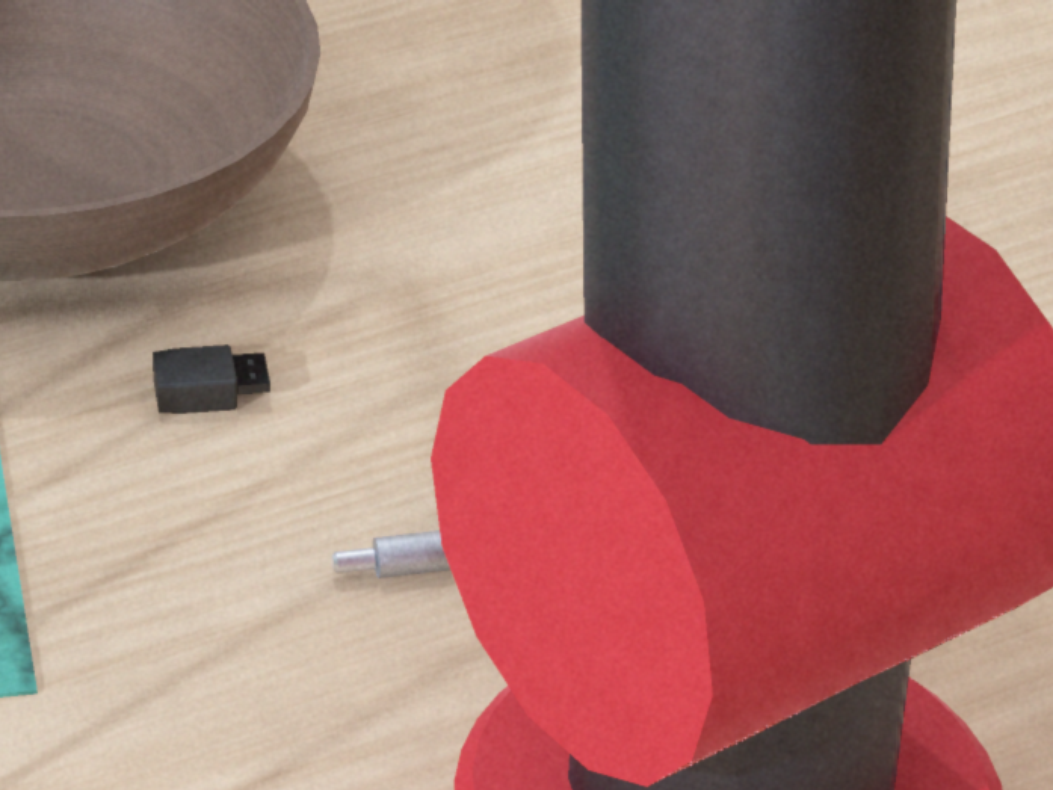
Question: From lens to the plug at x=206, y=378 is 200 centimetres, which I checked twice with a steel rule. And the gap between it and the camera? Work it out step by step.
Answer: Distance = 200.0 cm (your figure)
There's nothing to calculate: the depth is 200.0 cm.
